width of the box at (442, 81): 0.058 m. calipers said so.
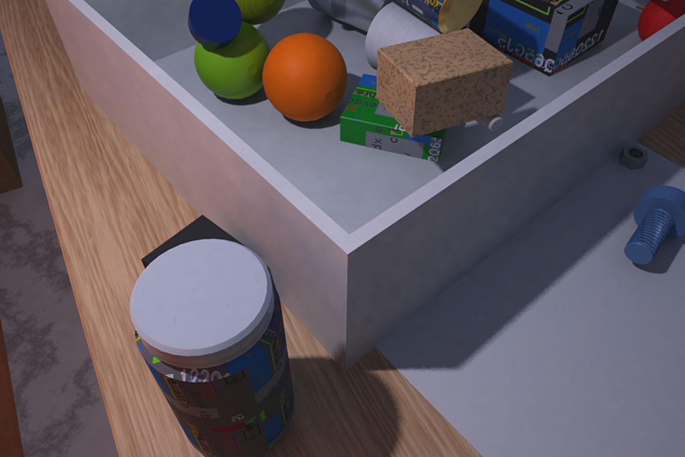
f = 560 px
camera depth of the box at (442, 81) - 0.314 m
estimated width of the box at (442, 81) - 0.058 m
